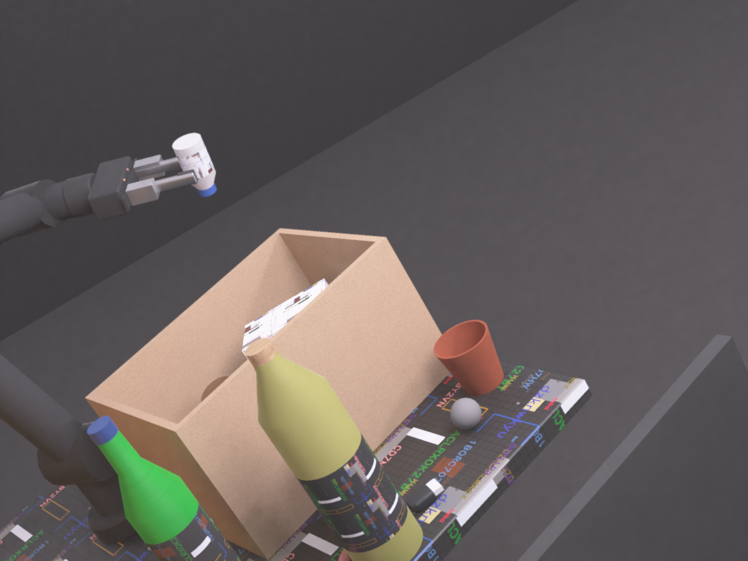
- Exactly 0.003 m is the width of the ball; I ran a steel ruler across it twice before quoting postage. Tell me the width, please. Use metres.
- That 0.003 m doesn't fit this picture. I'd estimate 0.04 m.
